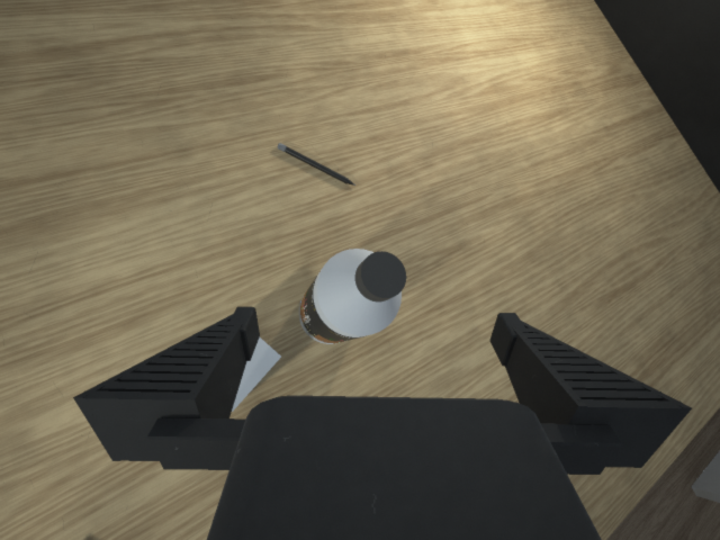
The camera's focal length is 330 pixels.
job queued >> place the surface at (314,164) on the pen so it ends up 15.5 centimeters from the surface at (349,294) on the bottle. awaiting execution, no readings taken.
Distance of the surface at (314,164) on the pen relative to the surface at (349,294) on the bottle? Measured point to point, the surface at (349,294) on the bottle and the surface at (314,164) on the pen are 22.4 centimeters apart.
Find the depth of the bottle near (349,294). The z-distance from the camera to the bottle near (349,294) is 21.7 centimeters.
